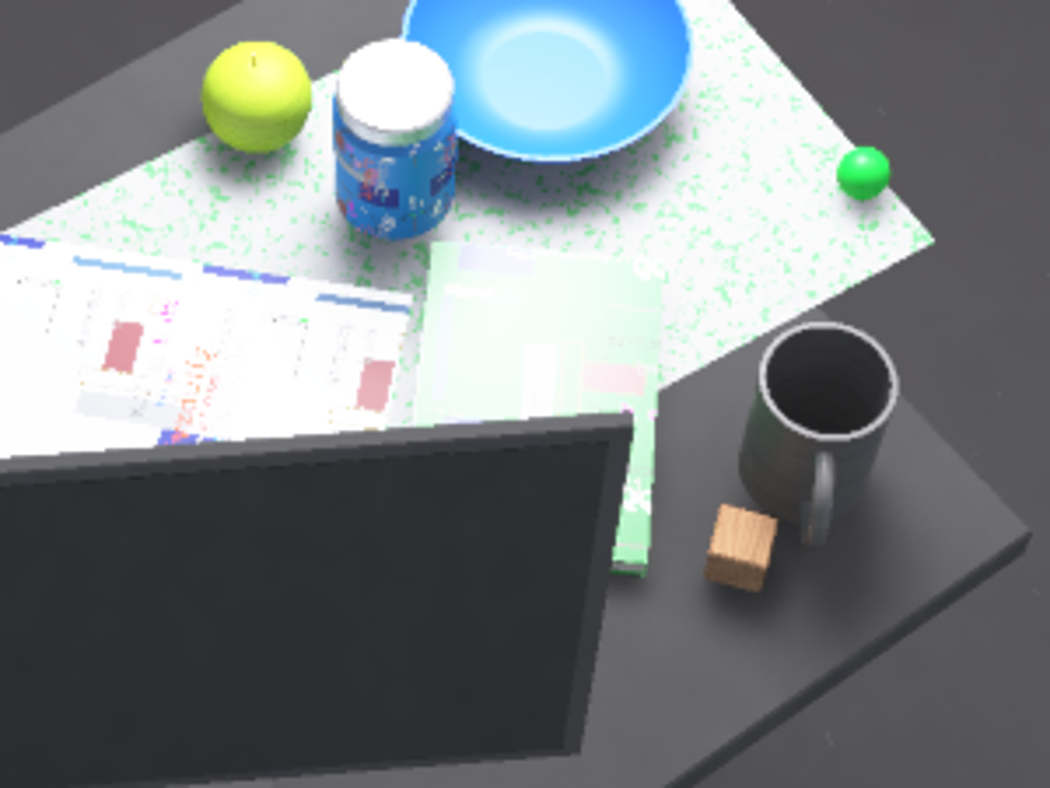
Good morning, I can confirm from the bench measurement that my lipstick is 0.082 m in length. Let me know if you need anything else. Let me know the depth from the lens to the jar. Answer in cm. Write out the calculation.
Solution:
Physical span ~ 11.5 cm
Edge pixels: (395, 40), (395, 236)
Span in pixels = 236 - 40 = 196 px
Focal length ~ 2470 px
Depth = focal length * physical span / span in pixels = 2470 * 11.5 / 196 = 144.9 cm
